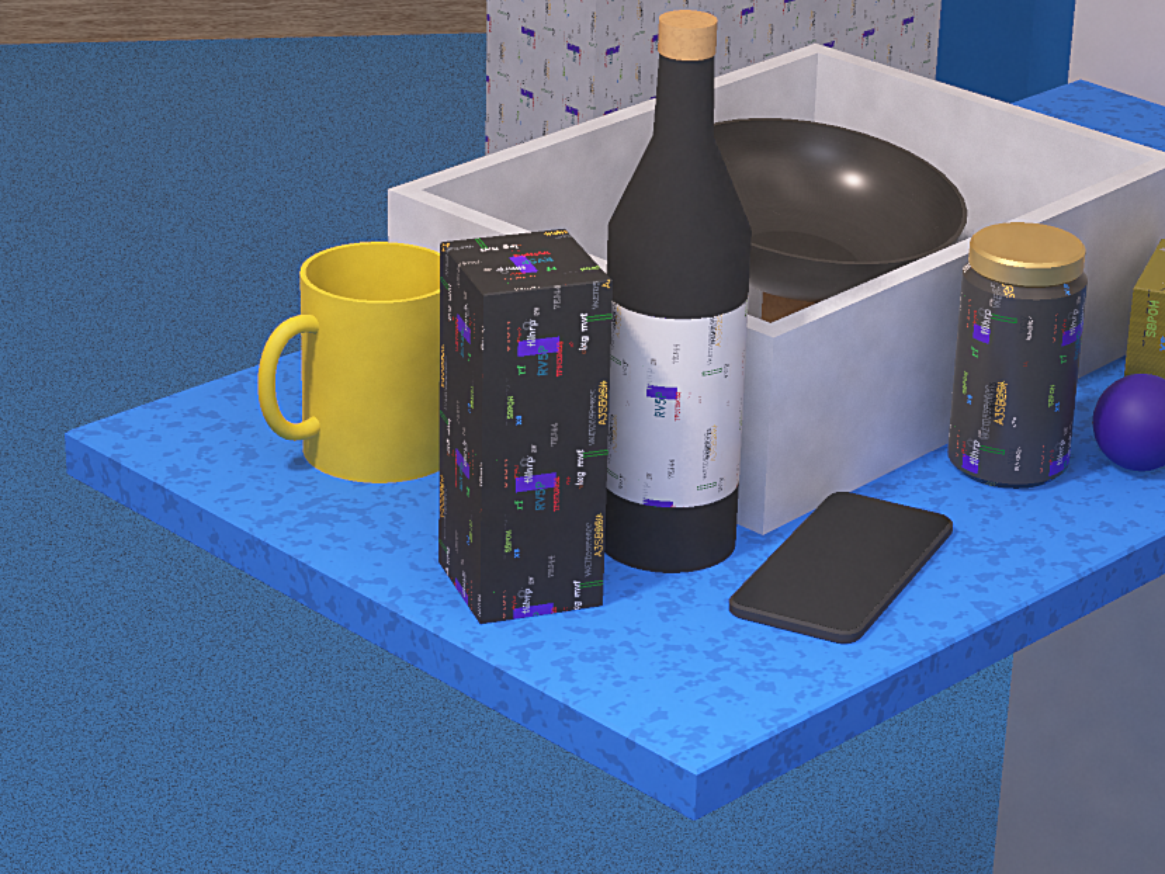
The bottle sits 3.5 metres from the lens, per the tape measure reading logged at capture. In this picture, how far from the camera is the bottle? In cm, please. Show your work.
Depth ≈ 350.0 cm (your figure)
There's nothing to calculate: the depth is 350.0 cm.
